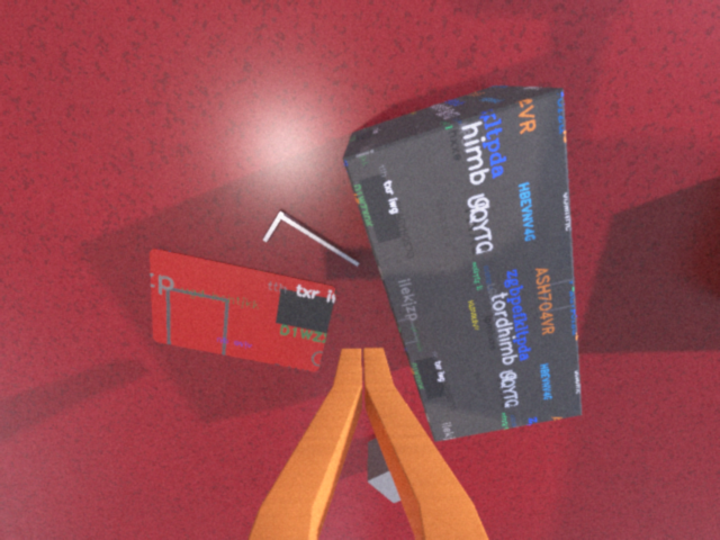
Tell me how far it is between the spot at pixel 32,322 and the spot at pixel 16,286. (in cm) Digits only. 2.1
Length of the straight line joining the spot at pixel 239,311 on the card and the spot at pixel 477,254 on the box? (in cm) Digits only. 12.1
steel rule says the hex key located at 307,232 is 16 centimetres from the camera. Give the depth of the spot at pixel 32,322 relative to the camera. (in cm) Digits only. 19
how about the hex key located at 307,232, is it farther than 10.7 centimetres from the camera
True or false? True.
